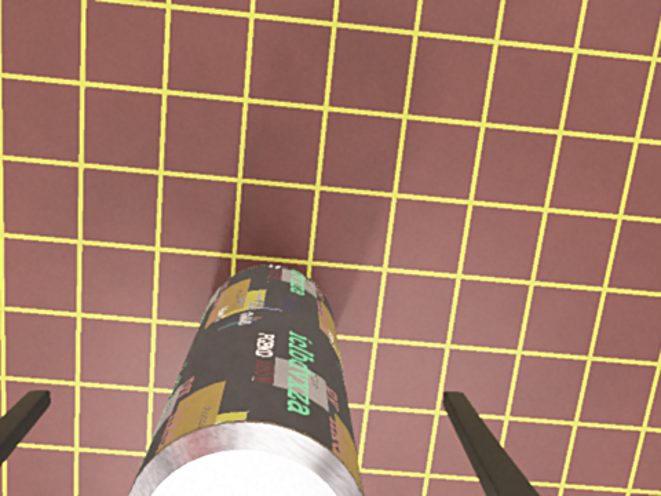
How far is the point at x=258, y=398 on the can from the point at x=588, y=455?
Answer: 20.3 cm
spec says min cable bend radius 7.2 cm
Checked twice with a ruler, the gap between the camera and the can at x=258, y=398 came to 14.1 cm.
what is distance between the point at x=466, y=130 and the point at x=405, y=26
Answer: 4.6 cm
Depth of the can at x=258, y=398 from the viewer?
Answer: 14.1 cm
